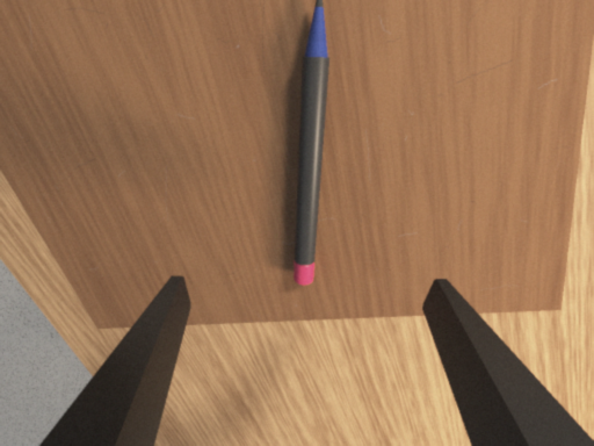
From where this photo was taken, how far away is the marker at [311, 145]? Around 15.4 cm.
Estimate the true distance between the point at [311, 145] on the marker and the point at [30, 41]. Around 16.8 cm.
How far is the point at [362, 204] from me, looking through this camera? Around 17.5 cm.
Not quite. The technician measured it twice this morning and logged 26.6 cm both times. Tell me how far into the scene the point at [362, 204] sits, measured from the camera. 26.6 cm.
